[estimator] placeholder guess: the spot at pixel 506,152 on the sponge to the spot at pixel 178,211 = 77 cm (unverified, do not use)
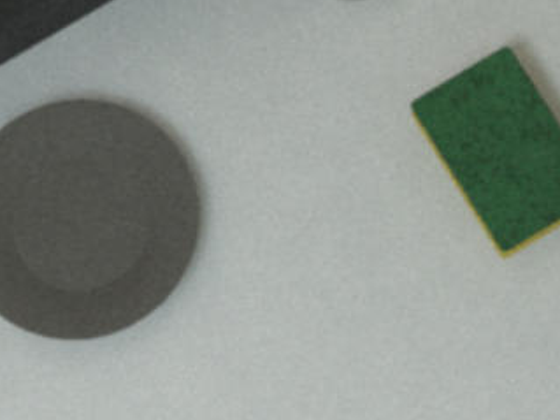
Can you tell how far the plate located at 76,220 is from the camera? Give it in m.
about 1.58 meters
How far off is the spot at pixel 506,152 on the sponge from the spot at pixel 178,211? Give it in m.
about 0.2 meters
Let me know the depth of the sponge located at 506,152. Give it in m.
about 1.54 meters
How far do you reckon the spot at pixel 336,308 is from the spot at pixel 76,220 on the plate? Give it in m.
about 0.16 meters
